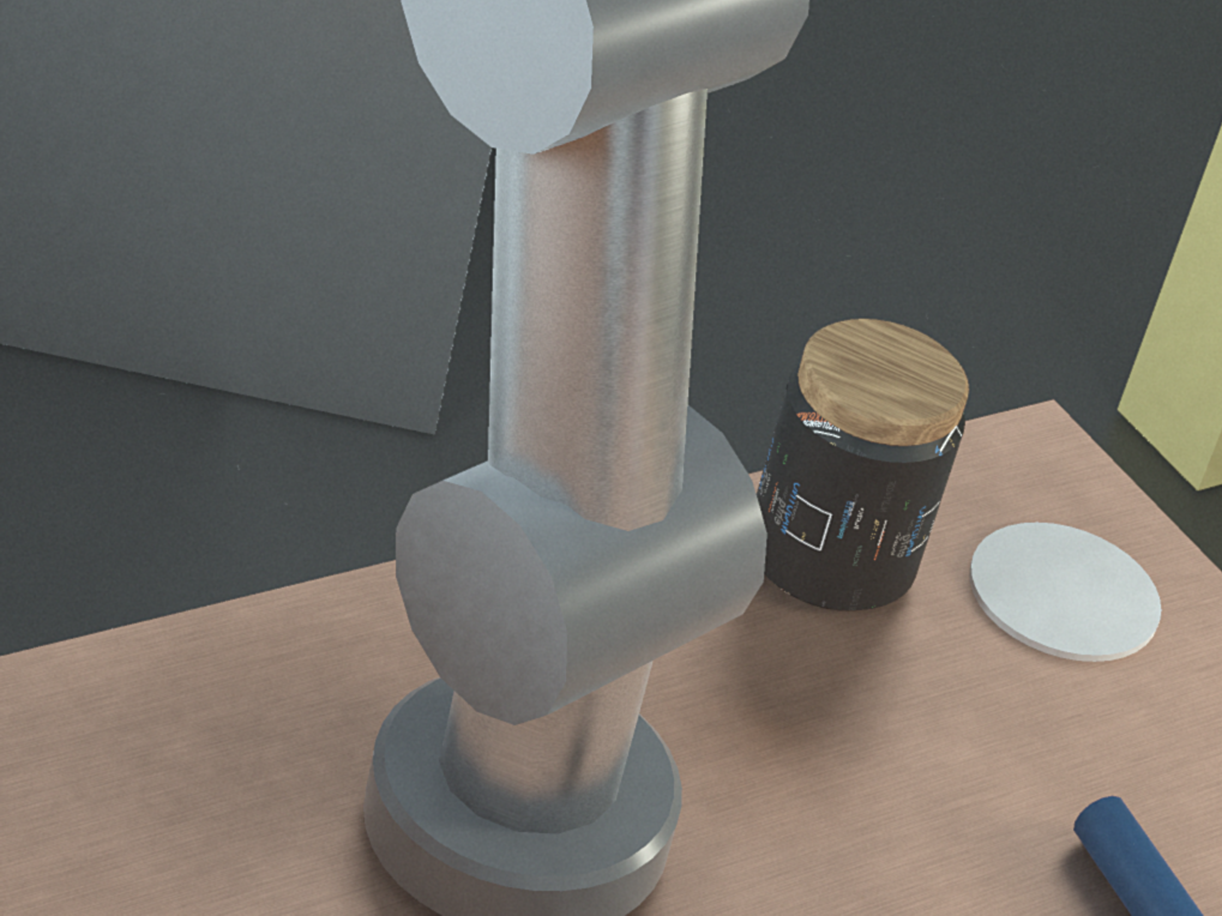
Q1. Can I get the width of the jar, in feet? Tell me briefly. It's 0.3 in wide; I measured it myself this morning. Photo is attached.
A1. I think there's been a mix-up: it looks like 0.3 feet, not 0.3 in.

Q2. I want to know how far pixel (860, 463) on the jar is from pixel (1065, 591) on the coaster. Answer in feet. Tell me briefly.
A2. Just about 0.5 feet.

